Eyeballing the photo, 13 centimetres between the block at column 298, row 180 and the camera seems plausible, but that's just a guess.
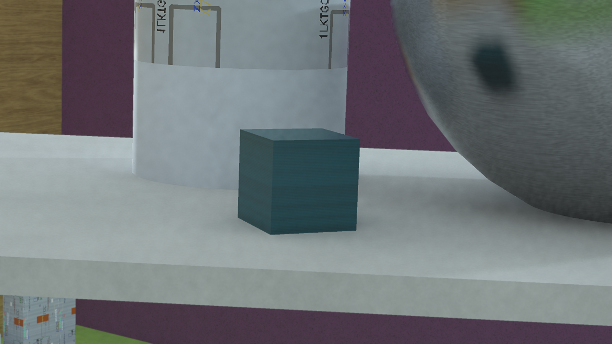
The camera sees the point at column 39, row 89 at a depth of 448 centimetres.
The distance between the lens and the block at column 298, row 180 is 33 centimetres.
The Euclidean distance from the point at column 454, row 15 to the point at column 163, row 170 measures 12 centimetres.
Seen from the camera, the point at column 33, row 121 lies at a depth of 447 centimetres.
